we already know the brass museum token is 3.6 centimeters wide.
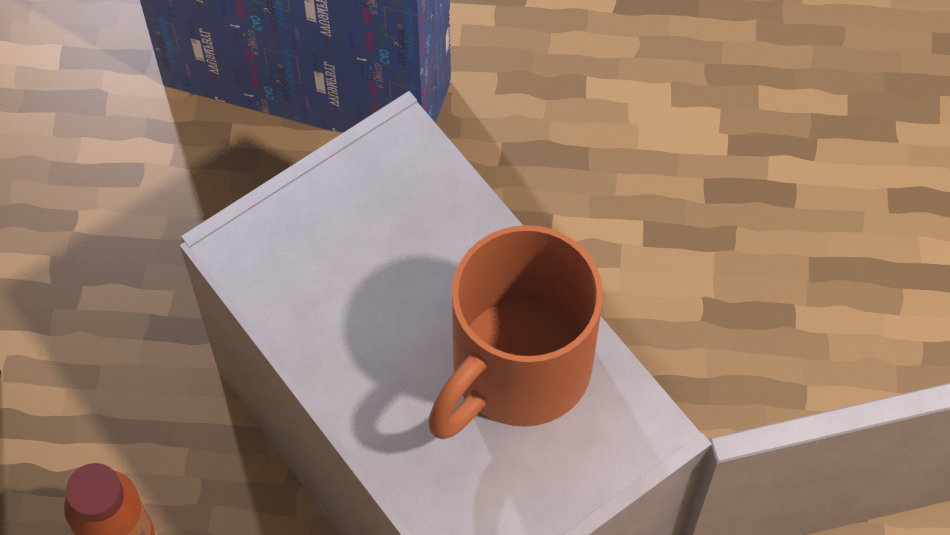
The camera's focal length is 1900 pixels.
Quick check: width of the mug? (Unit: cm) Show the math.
Depth ~ 91.8 cm
Edge pixels: (452, 326), (594, 351)
Size in the image = sqrt((594 - 452)**2 + (351 - 326)**2) = 144 px
True size = depth * size in the image / focal length = 91.8 * 144 / 1900 = 7.0 cm
